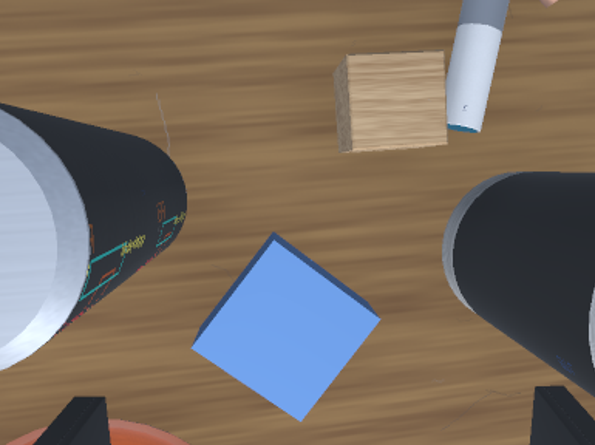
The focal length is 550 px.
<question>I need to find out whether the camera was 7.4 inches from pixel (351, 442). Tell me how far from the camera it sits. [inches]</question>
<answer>9.8 inches, roughly.</answer>
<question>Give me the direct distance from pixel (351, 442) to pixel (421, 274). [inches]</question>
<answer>I'd say 3.3 inches.</answer>
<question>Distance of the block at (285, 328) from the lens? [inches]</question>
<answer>I'd estimate 8.3 inches.</answer>
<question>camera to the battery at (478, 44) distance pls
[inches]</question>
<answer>It's about 8.5 inches away.</answer>
